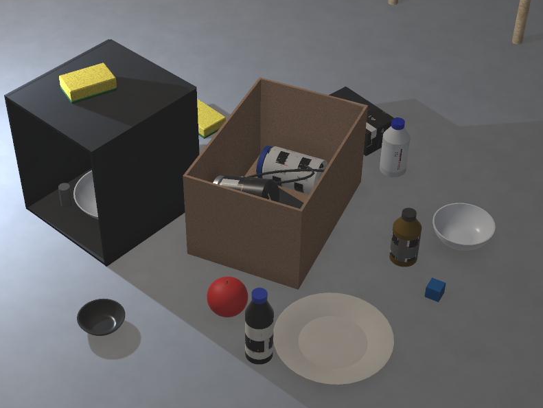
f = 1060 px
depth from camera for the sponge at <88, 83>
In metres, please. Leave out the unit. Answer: 2.16
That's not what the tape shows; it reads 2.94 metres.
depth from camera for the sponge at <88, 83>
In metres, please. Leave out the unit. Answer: 2.94
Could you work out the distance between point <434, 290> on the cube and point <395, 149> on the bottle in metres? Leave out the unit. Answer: 0.54
